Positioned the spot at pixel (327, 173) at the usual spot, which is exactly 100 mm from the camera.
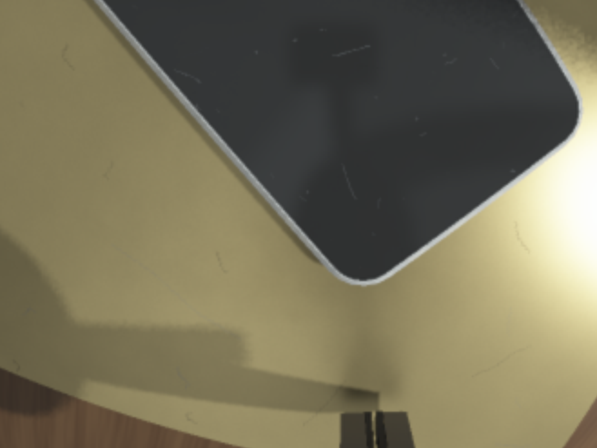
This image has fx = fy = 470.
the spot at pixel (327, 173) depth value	100 mm
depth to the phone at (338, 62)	92 mm
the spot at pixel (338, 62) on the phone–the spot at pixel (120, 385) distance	112 mm
